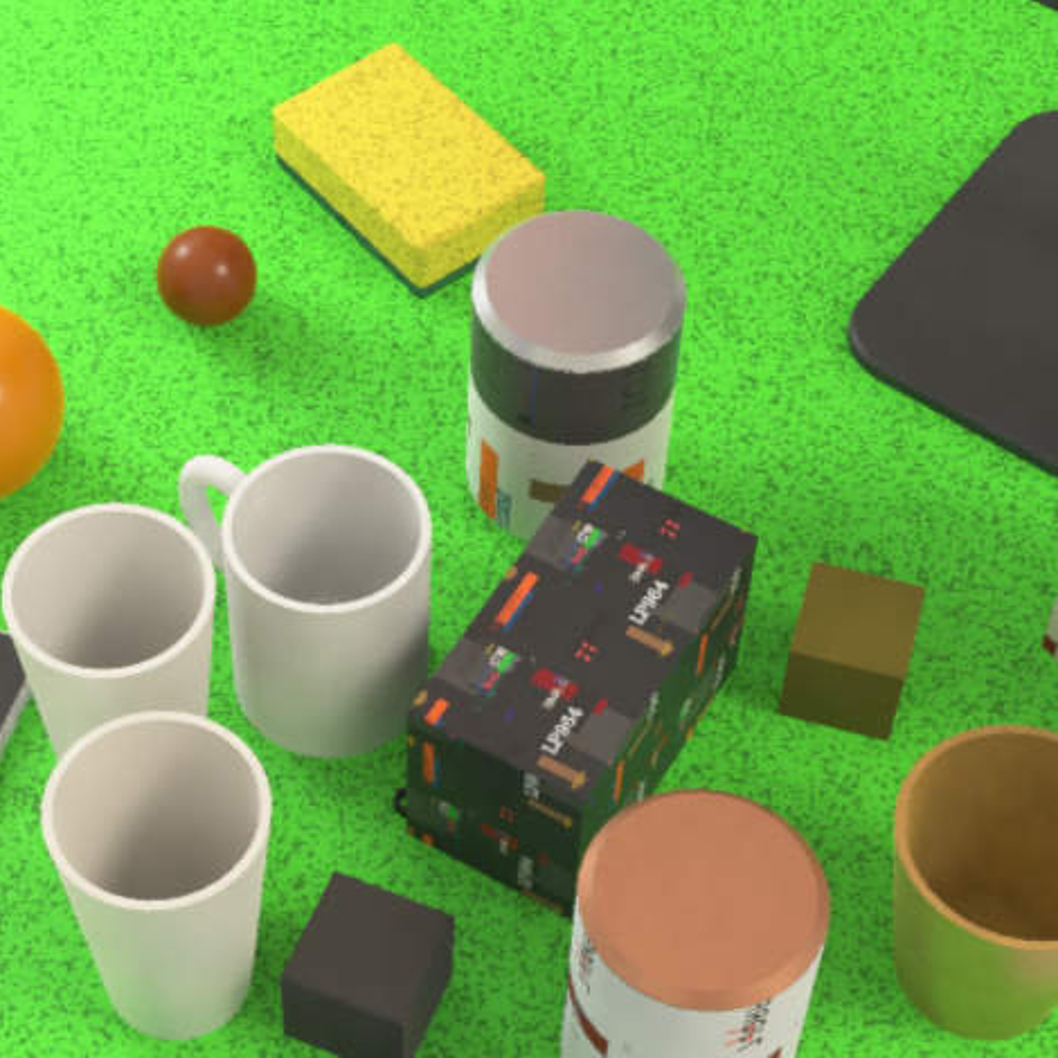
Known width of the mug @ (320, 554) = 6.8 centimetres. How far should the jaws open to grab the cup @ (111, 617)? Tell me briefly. 6.5 centimetres
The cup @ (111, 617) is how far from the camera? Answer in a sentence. That's 92.9 centimetres.
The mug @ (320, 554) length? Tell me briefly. 10.9 centimetres.
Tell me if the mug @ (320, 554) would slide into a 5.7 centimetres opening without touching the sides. No.
